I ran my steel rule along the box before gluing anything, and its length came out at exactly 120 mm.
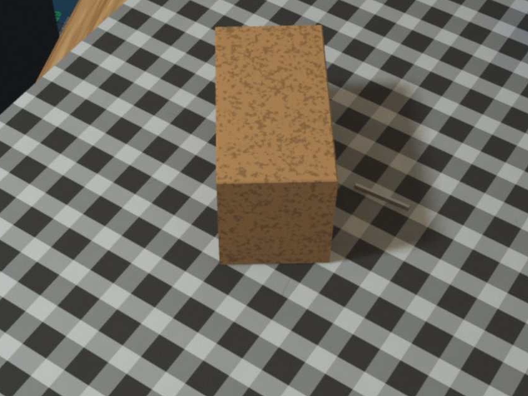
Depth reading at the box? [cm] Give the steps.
Real size = 12.0 cm (as stated)
Endpoints: (274, 25), (278, 263)
Apparent size = √((278 - 274)² + (263 - 25)²) = 238 px
Focal length ≈ 1020 px
Depth = focal length × real size / apparent size = 1020 × 12.0 / 238 = 51.4 cm
